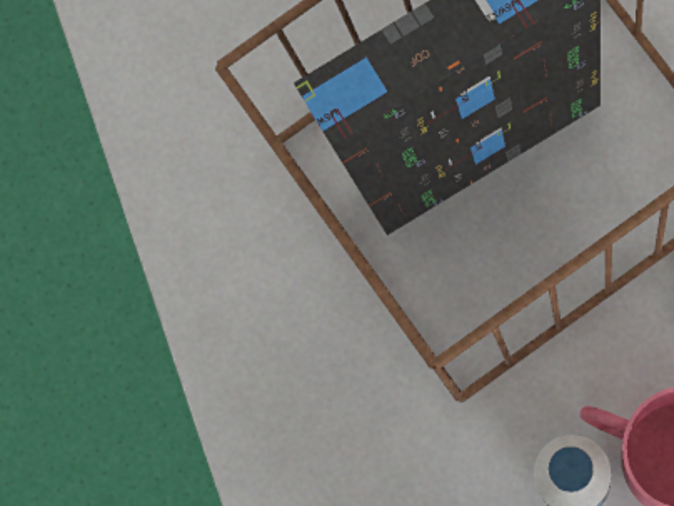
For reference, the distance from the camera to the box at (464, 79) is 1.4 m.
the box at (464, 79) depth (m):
1.4
